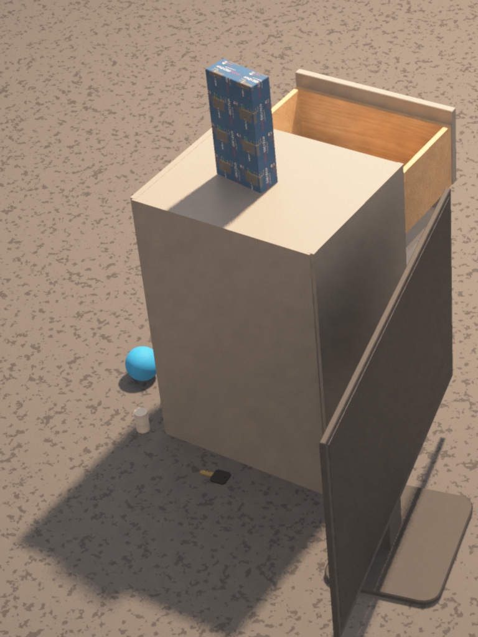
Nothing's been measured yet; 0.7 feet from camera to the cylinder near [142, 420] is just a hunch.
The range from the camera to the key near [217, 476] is 8.5 feet.
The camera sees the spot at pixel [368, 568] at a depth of 7.5 feet.
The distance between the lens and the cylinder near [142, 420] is 8.8 feet.
